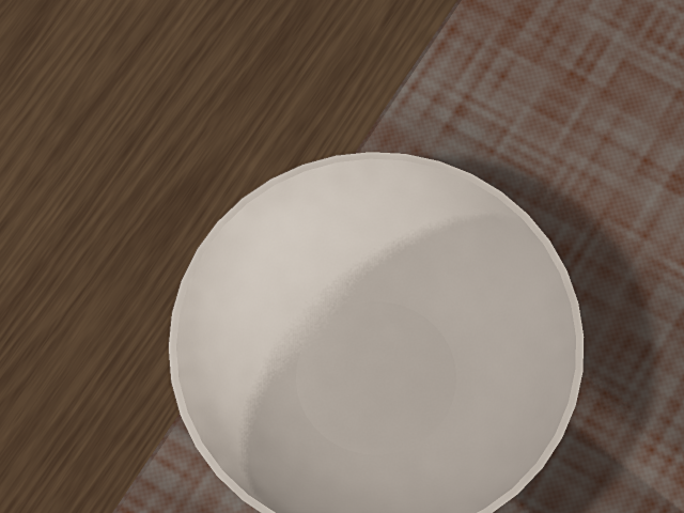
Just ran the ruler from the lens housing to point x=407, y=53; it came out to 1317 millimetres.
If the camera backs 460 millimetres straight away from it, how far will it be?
1777 millimetres.

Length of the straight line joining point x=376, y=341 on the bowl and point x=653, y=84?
135 millimetres.

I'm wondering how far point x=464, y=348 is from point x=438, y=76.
101 millimetres.

